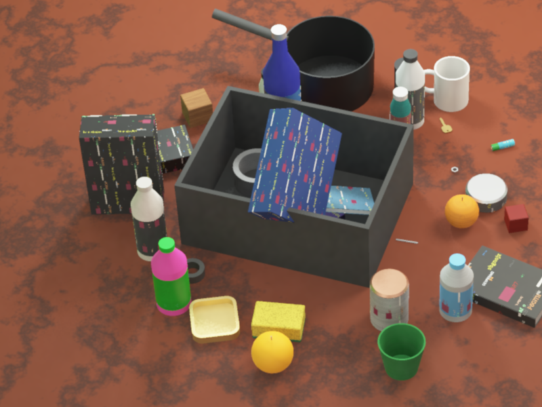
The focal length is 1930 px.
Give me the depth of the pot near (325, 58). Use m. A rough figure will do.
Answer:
Roughly 4.3 meters.
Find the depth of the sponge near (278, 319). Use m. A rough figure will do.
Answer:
Roughly 3.7 meters.
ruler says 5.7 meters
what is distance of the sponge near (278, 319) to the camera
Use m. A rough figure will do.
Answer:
5.7 meters.
